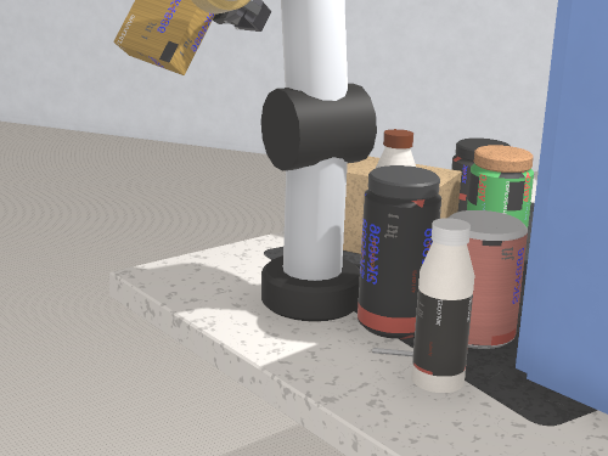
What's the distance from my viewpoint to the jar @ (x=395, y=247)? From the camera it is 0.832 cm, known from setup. About 0.832 metres, going by the photo. Is 0.832 cm a typo?
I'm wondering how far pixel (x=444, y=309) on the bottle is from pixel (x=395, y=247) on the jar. about 0.099 metres
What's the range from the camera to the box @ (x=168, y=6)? about 1.095 metres
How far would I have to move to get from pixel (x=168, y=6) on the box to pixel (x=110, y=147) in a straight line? about 2.926 metres
